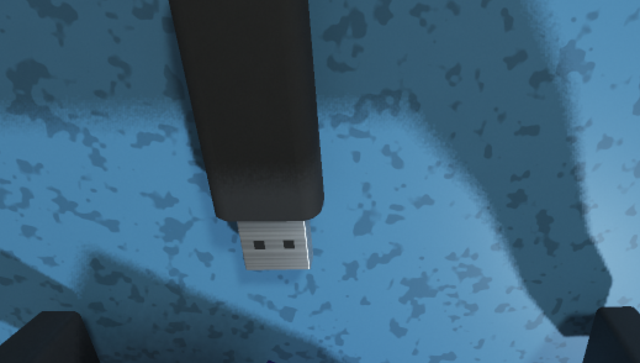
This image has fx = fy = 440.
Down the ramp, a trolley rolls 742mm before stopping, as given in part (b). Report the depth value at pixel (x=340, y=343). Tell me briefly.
I'd estimate 99mm.

